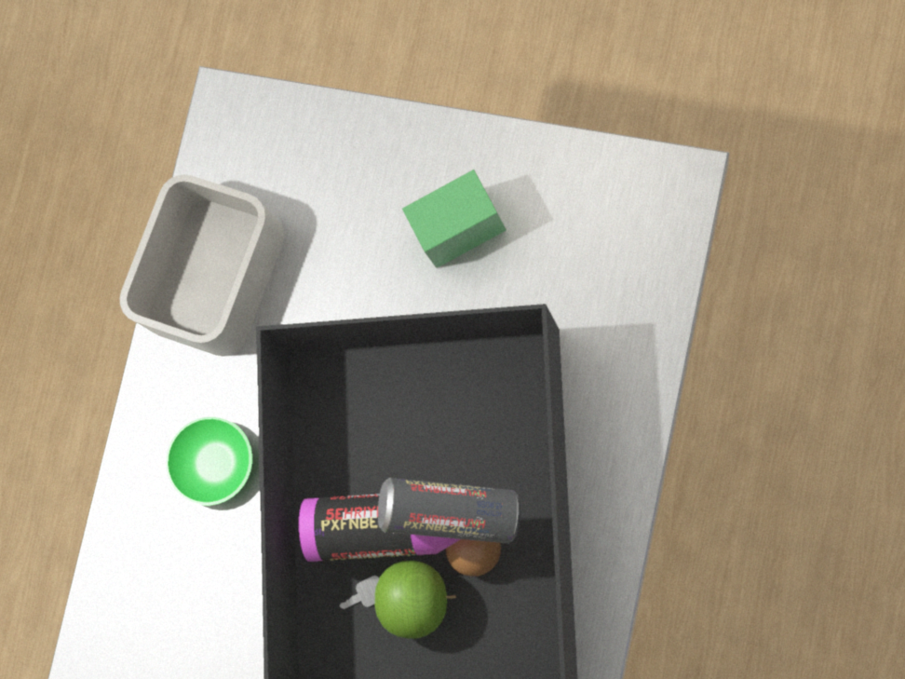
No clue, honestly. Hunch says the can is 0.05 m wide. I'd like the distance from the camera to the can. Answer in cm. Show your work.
Physical size ≈ 5.1 cm
Endpoints: (446, 536), (451, 484)
Size in pixels = sqrt((451 - 446)^2 + (536 - 484)^2) = 52 px
Focal length ≈ 1740 px
Distance = focal length * physical size / size in pixels = 1740 * 5.1 / 52 = 170.7 cm
